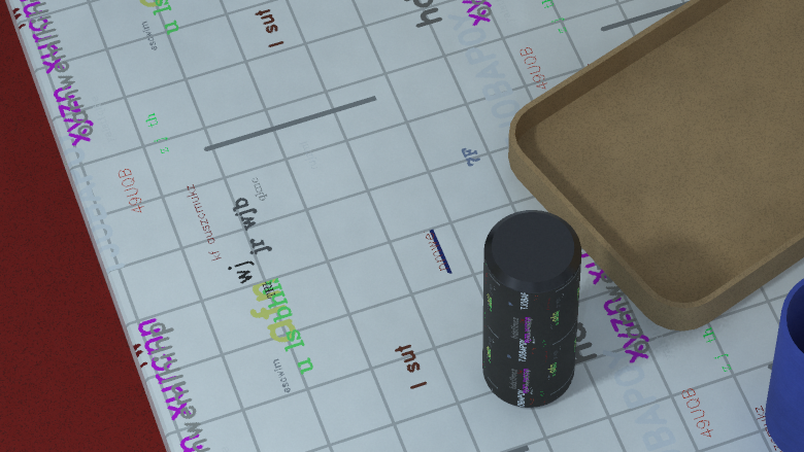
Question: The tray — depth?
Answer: 1.87 m

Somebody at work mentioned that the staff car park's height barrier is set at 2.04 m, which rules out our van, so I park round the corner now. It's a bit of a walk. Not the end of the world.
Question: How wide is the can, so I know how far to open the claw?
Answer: 0.05 m

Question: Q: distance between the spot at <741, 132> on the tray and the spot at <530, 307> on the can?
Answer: 0.26 m

